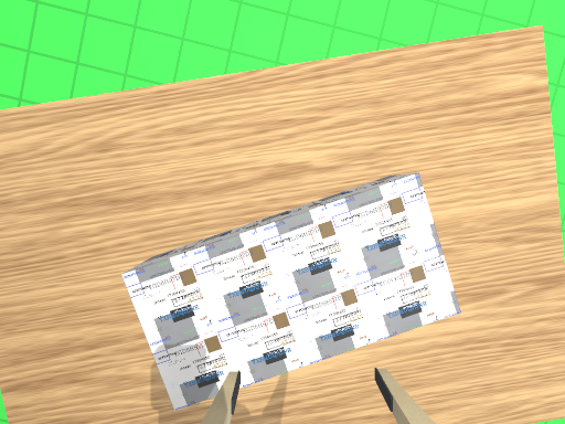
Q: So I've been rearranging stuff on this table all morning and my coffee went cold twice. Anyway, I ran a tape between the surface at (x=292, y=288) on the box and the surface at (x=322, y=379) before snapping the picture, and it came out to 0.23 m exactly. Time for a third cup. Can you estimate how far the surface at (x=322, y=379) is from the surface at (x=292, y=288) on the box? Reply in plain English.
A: The distance from the surface at (x=292, y=288) on the box to the surface at (x=322, y=379) is 0.23 m.
